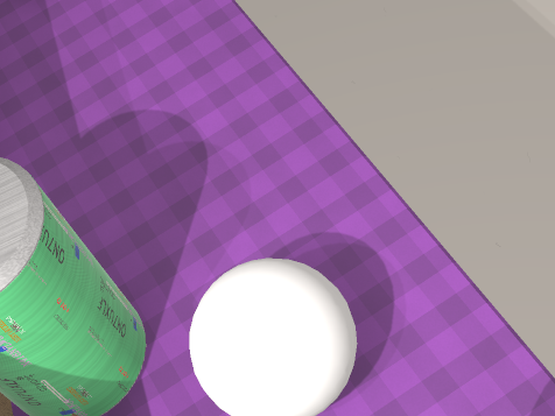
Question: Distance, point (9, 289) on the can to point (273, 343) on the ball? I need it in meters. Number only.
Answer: 0.097

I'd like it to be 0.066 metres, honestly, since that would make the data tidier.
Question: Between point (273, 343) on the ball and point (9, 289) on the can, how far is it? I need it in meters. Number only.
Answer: 0.097

